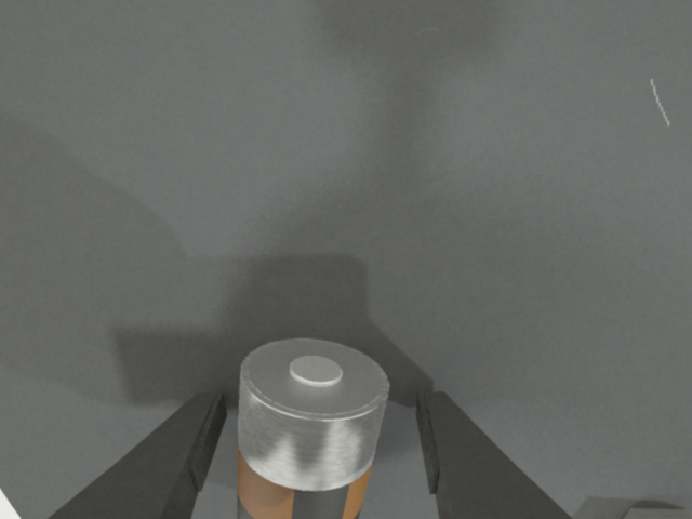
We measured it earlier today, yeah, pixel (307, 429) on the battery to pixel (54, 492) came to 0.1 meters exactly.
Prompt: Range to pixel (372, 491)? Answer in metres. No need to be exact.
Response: 0.11

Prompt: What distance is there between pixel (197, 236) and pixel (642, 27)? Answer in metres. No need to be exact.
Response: 0.09

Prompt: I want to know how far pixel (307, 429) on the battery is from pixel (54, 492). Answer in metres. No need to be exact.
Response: 0.1

